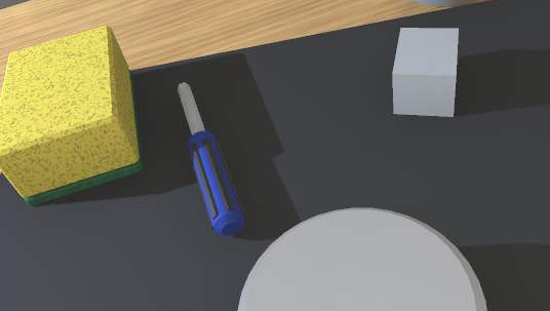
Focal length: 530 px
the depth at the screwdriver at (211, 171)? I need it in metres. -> roughly 0.264 meters
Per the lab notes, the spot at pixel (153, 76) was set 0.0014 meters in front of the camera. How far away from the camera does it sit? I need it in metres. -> It looks closer to 0.357 meters, so I'd double-check that 0.0014 meters.
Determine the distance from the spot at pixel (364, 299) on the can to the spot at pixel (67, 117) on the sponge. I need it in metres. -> roughly 0.177 meters
